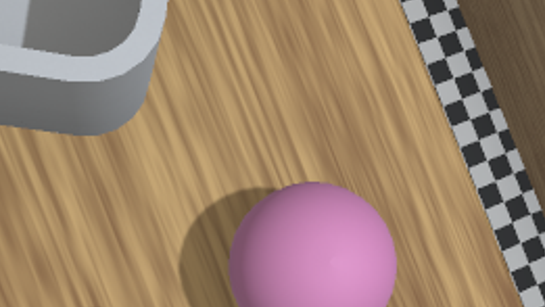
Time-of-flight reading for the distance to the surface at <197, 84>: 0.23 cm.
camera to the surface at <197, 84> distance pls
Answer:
I think there's been a mix-up: it looks like 0.227 m, not 0.23 cm.
